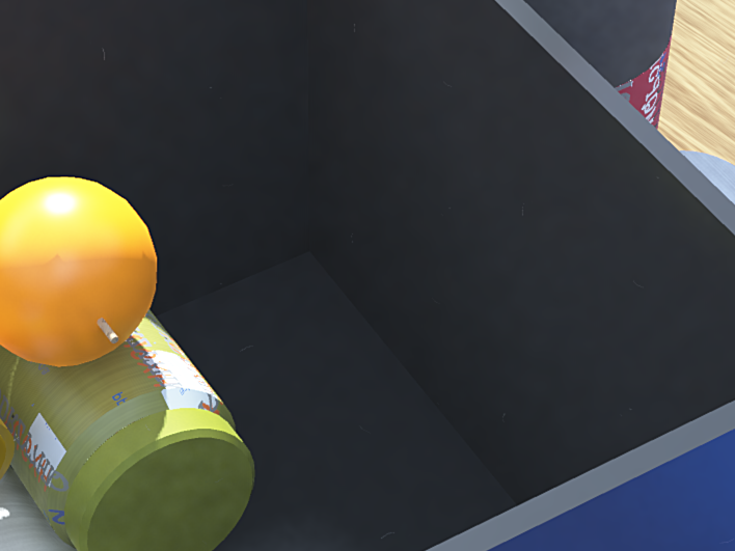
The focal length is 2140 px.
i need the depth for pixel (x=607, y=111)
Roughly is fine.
64 centimetres.
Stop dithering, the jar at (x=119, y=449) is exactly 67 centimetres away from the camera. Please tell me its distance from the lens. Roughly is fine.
67 centimetres.
